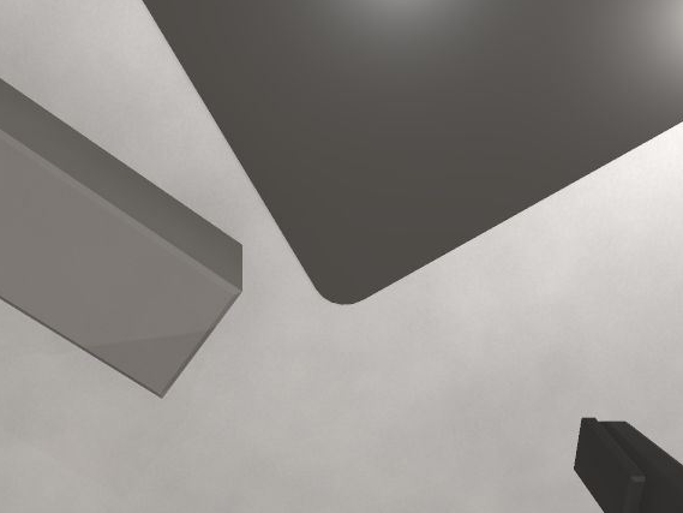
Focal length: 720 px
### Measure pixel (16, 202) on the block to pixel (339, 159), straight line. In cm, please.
9.3

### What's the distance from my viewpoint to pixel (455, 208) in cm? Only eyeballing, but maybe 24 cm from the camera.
22.4

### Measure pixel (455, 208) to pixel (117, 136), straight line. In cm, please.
10.3

